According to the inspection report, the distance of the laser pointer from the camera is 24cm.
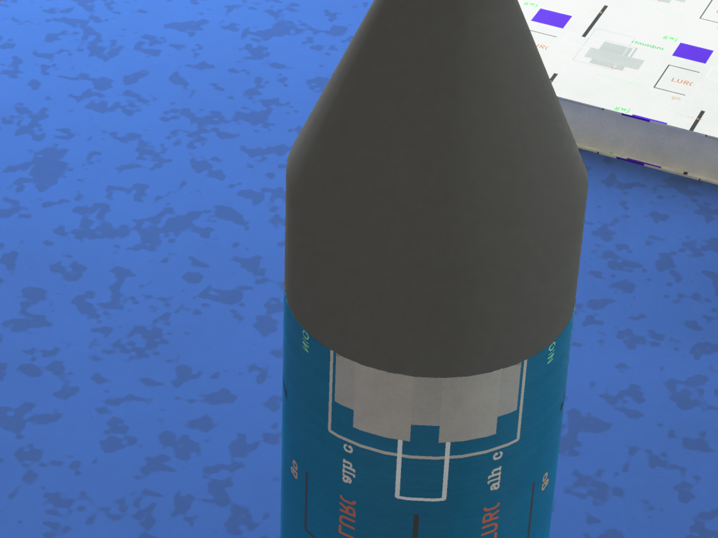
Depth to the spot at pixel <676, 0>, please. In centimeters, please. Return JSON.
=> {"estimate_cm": 97}
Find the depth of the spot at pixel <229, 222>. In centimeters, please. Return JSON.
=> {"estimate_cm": 86.3}
